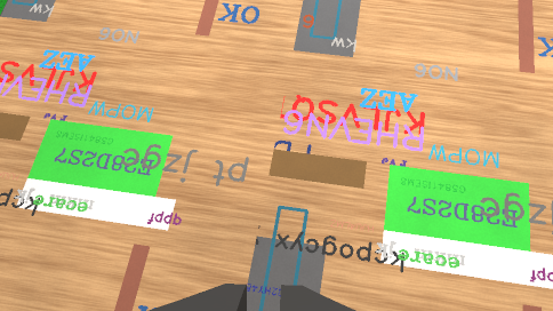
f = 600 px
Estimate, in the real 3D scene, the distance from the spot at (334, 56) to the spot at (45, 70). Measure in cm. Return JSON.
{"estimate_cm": 14}
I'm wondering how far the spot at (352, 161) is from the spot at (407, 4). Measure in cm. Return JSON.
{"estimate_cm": 9}
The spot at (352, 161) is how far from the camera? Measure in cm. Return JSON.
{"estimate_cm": 26}
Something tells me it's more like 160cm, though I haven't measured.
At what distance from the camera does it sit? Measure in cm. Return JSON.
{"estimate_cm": 26}
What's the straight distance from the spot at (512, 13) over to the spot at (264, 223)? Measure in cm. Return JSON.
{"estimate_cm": 16}
